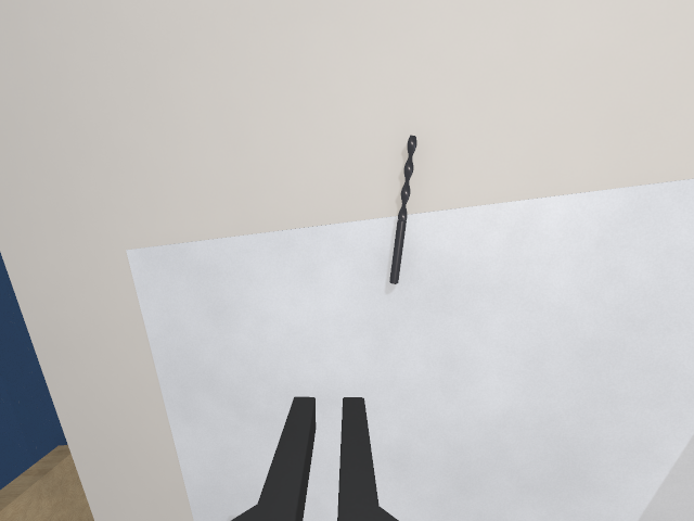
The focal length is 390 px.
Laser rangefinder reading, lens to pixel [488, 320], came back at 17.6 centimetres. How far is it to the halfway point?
8.8 centimetres
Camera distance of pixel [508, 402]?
approx. 18.3 centimetres
